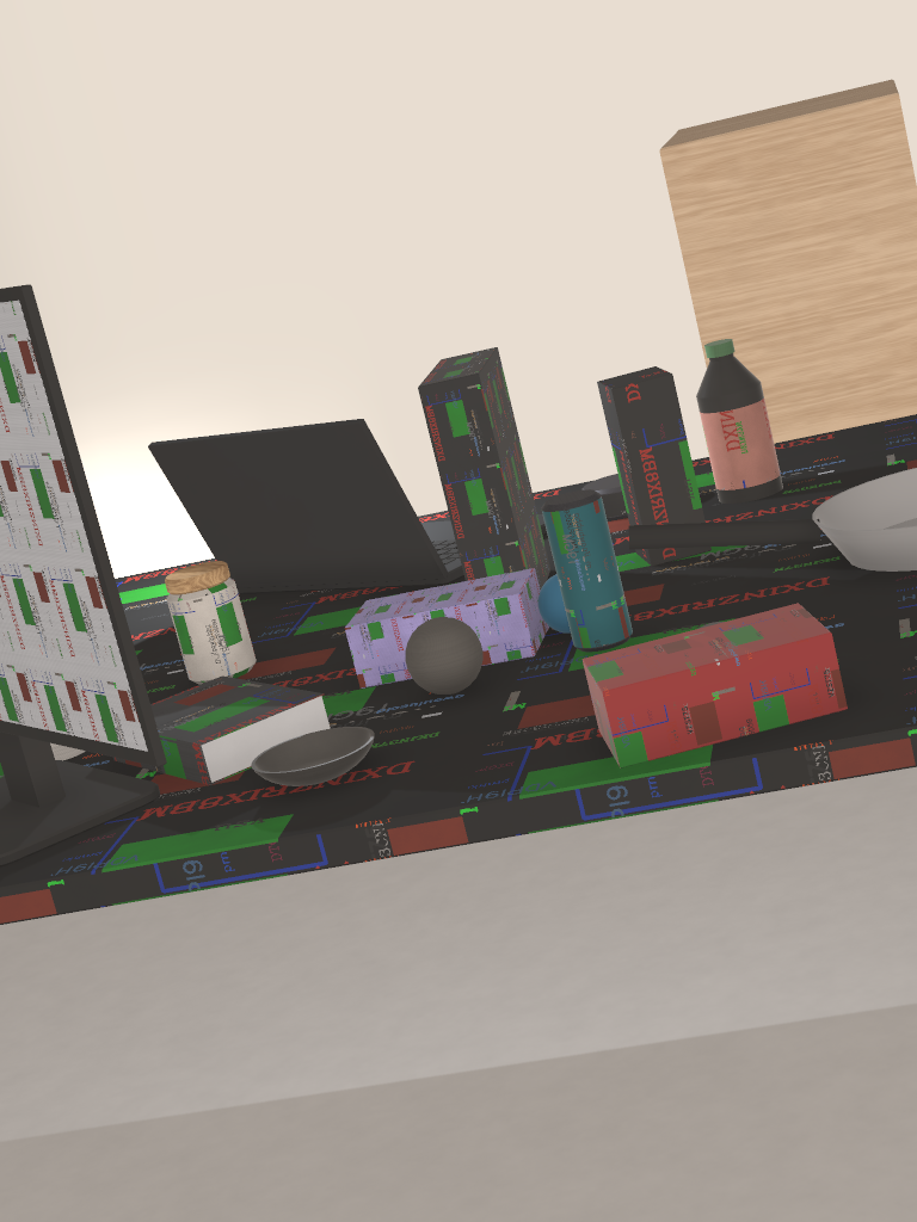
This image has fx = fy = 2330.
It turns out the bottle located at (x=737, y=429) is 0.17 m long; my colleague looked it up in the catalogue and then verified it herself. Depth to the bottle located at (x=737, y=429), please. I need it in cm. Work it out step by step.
Real span ≈ 17.0 cm (from the question)
Endpoints: (718, 340), (752, 500)
Span in pixels = √((752 − 718)² + (500 − 340)²) = 164 px
Distance from the camera = focal length × real span / span in pixels = 2330 × 17.0 / 164 = 241.5 cm
